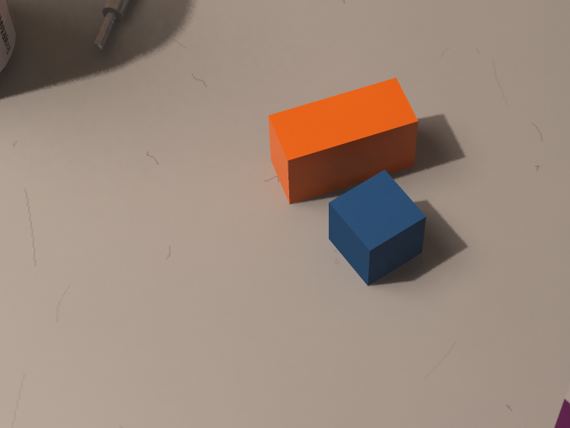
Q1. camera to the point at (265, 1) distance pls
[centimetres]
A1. 55.8 cm

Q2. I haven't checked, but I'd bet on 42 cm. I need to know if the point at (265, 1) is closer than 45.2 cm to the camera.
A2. No

